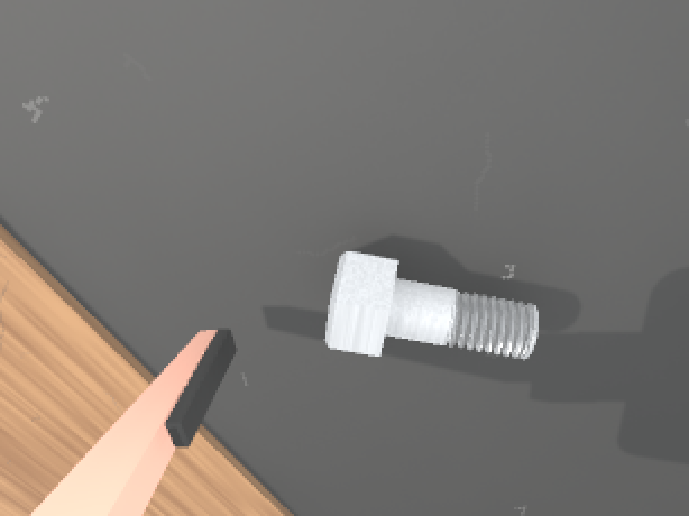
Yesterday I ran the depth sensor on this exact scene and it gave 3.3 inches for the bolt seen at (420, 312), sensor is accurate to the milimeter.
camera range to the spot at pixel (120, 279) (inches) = 4.2
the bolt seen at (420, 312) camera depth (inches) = 3.3
